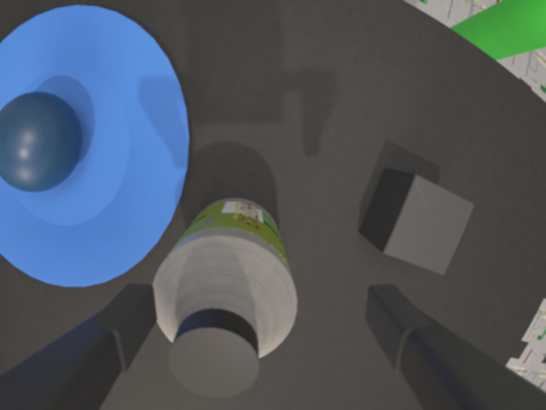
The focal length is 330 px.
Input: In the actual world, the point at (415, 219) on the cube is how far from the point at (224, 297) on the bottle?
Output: 12.7 cm
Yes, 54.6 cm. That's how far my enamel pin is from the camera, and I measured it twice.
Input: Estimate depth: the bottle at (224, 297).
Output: 11.4 cm
